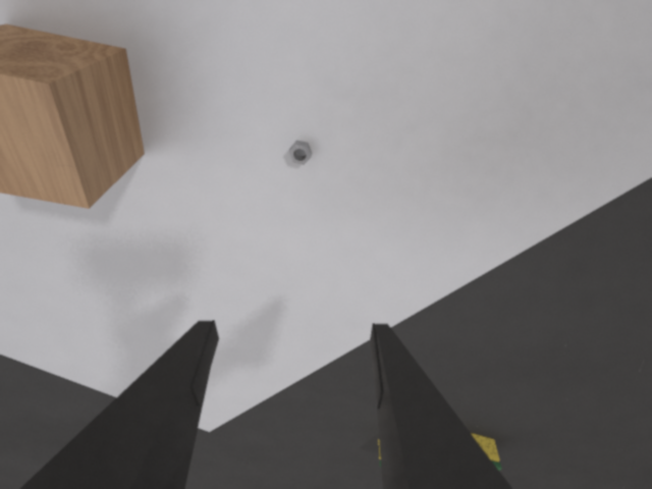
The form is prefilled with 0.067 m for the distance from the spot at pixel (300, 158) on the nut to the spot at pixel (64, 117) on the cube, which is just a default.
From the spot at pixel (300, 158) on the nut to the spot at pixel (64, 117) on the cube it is 0.092 m.
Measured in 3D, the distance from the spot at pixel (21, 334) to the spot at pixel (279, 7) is 0.334 m.
